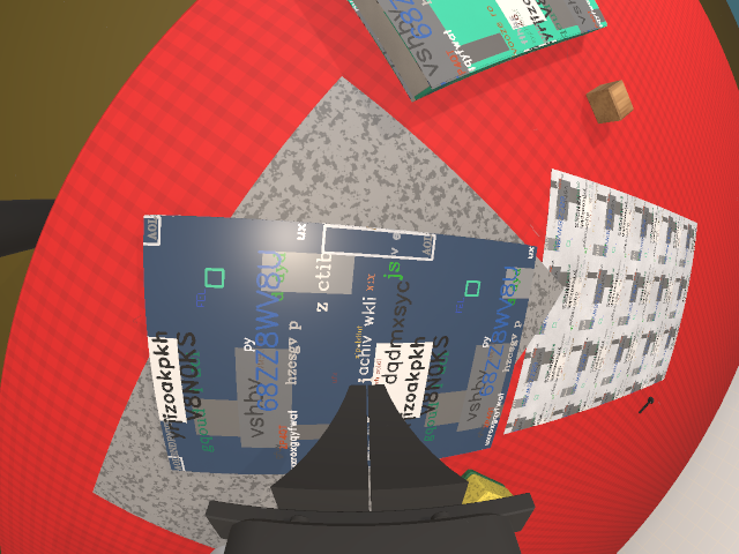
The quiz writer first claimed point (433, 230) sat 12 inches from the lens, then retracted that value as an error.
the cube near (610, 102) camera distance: 7.6 inches
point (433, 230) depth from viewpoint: 7.7 inches
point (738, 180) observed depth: 13.3 inches
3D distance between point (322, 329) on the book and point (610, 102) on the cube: 10.2 inches
